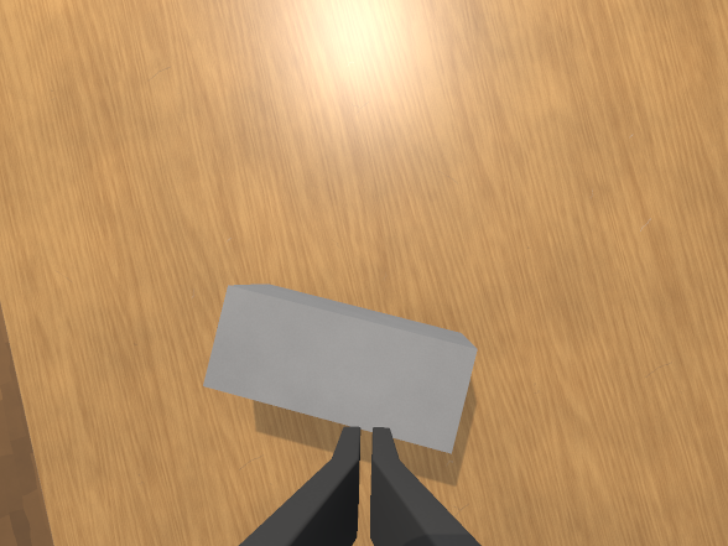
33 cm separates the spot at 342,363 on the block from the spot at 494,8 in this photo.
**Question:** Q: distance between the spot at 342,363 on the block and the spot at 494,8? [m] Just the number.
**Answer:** 0.33

